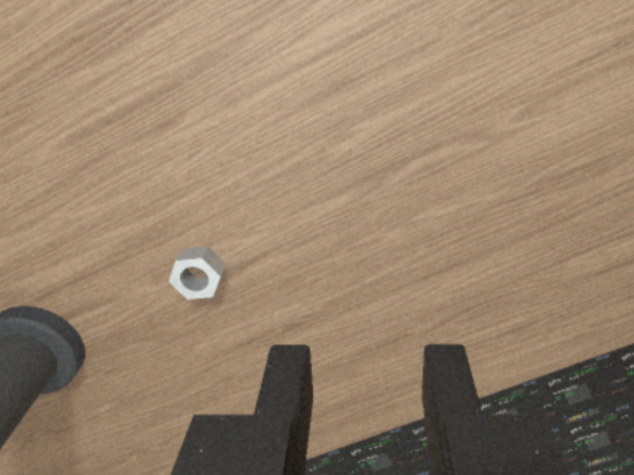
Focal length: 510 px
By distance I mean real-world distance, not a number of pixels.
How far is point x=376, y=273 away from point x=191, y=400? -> approx. 238mm
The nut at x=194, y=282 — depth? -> approx. 454mm
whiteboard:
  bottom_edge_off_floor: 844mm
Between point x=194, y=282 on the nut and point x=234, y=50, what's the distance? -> approx. 201mm
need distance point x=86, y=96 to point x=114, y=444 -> approx. 372mm
